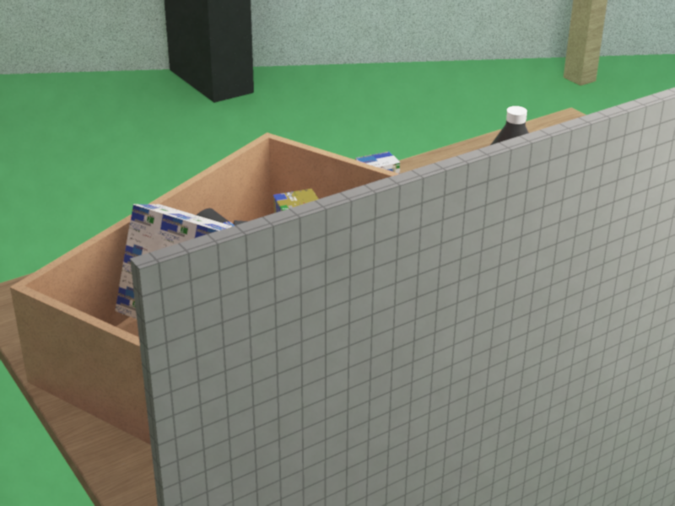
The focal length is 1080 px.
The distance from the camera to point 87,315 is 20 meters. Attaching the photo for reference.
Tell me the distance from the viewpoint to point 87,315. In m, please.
That 20 meters doesn't fit this picture. I'd estimate 1.46 meters.
